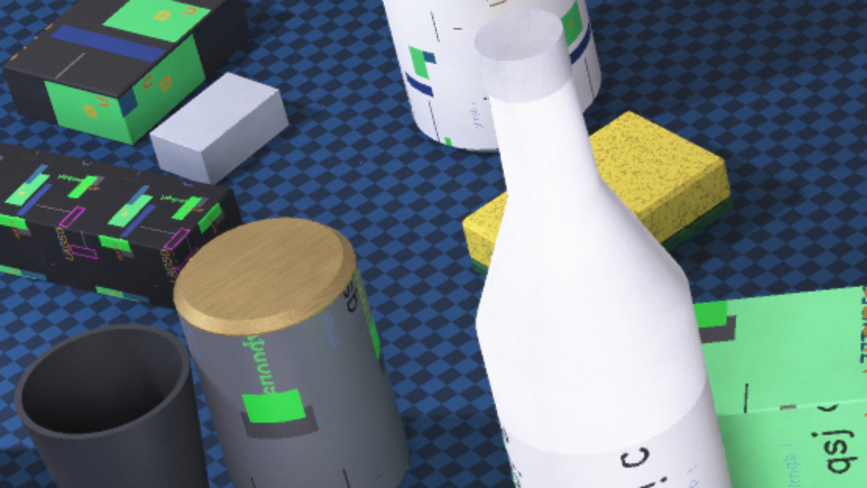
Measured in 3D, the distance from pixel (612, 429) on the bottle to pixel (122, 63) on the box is 0.57 m.
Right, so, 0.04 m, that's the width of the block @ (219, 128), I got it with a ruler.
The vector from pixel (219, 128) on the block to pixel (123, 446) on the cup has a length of 0.32 m.
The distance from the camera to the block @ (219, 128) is 1.9 m.
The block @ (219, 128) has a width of 0.04 m.
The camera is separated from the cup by 1.63 m.
